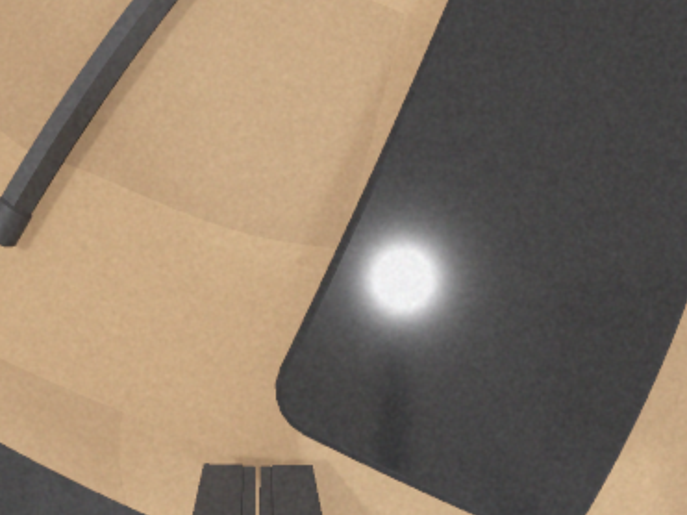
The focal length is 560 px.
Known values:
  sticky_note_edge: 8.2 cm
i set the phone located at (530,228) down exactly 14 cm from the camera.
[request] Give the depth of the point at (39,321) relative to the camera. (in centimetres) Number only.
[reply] 15.8
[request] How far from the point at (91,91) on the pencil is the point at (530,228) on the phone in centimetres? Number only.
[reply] 13.1
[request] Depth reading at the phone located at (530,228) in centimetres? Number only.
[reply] 14
